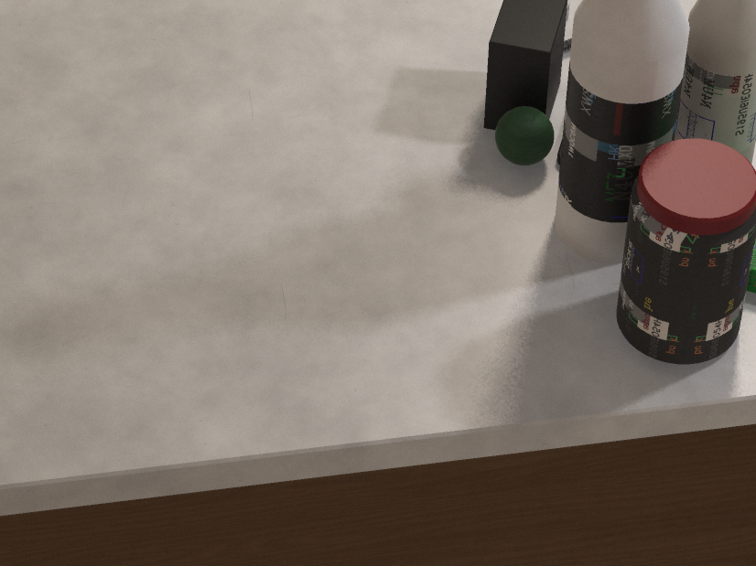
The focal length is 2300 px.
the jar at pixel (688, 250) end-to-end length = 15 cm
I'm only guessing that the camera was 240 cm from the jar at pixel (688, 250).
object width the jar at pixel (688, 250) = 8 cm
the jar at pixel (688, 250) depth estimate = 145 cm
